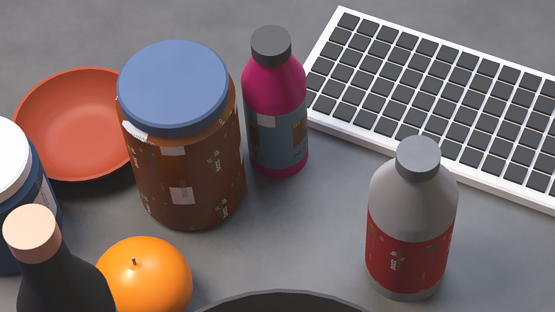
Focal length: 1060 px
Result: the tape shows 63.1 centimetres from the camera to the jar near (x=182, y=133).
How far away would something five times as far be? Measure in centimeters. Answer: 315.5
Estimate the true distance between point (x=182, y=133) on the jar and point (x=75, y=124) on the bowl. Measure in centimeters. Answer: 17.1
